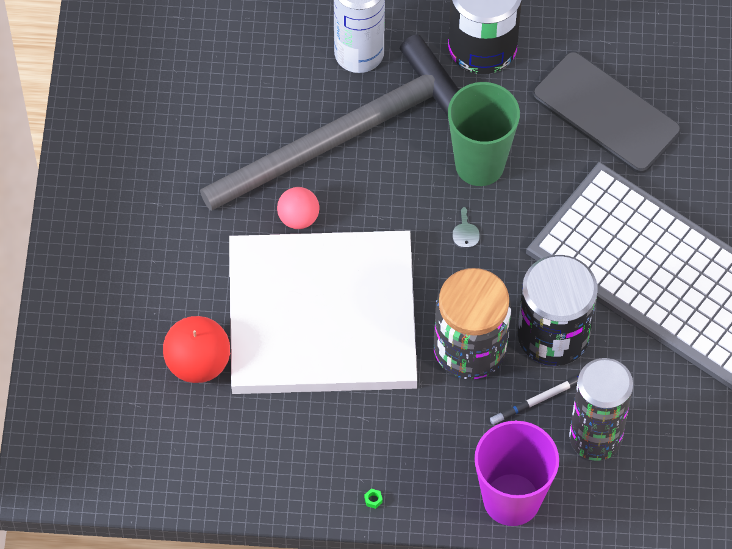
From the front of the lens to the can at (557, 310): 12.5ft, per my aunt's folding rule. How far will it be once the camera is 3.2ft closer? That comes to 9.3ft.
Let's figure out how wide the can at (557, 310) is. 0.3ft
